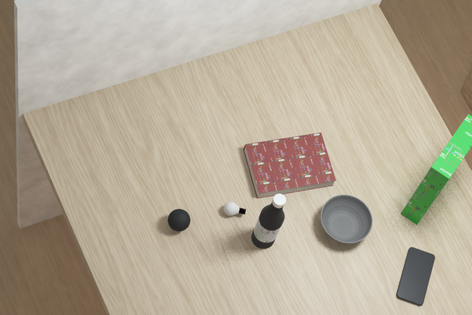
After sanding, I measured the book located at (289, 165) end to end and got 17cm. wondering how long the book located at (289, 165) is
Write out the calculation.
Physical span = 17.0 cm (your figure)
No estimate is needed, so the answer is 17.0 cm.
